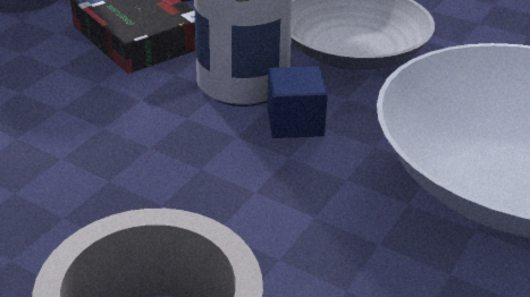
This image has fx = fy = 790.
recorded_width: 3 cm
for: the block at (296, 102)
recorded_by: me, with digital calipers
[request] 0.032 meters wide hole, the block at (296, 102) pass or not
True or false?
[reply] True.
